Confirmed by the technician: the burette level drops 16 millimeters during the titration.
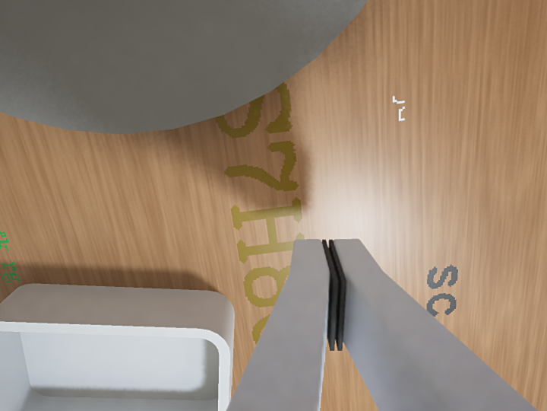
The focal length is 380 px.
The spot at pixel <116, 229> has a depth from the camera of 146 millimeters.
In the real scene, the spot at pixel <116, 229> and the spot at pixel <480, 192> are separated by 142 millimeters, point to point.
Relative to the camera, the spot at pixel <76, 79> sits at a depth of 116 millimeters.
